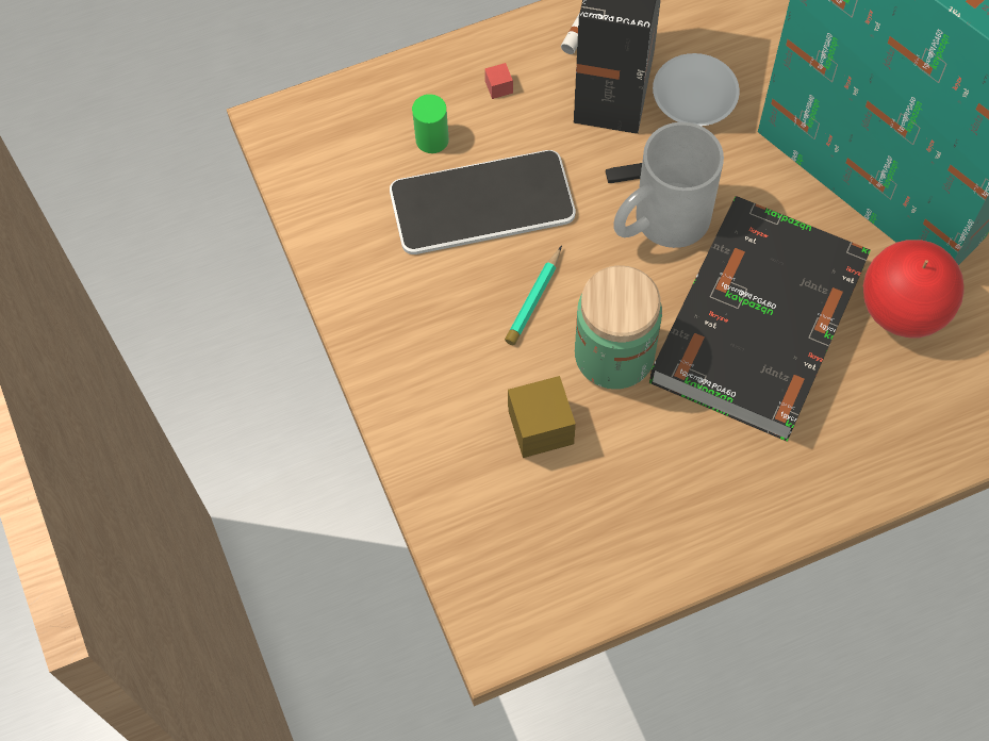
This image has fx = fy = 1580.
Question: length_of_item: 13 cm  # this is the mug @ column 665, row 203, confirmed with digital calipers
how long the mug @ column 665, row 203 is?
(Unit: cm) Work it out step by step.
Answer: Physical size = 13.0 cm (your figure)
Answer: 13.0 cm
